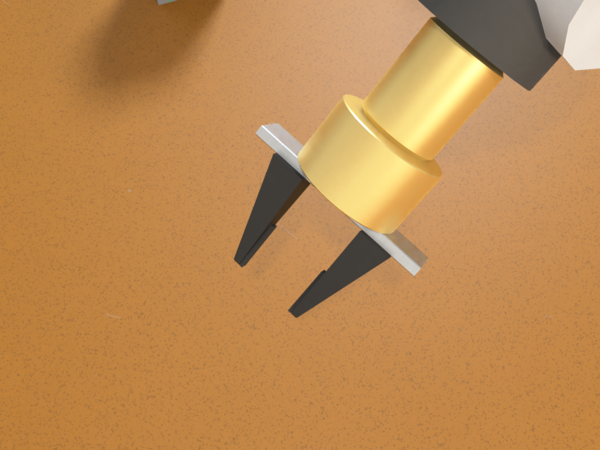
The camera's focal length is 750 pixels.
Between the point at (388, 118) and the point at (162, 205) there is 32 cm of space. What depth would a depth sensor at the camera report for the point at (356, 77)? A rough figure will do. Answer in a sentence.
That's 68 cm.
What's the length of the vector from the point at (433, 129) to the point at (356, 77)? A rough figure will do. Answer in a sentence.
I get 35 cm.
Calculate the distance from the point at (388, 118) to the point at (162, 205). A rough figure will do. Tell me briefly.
32 cm
